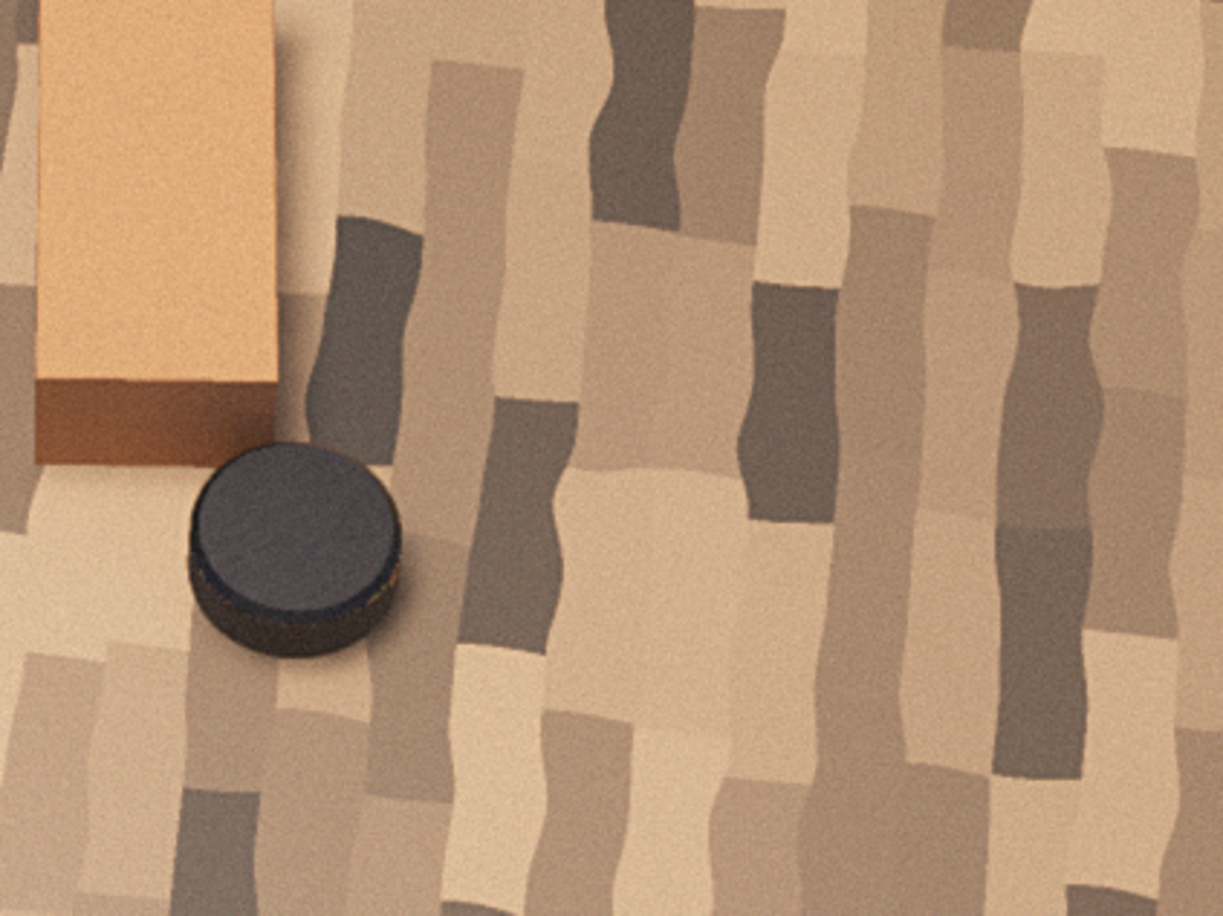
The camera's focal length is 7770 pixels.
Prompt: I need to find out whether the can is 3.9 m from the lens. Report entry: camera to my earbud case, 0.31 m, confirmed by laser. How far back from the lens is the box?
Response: 3.14 m.

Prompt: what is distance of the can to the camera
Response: 3.08 m.

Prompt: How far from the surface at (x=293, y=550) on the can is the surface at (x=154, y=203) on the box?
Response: 0.16 m.

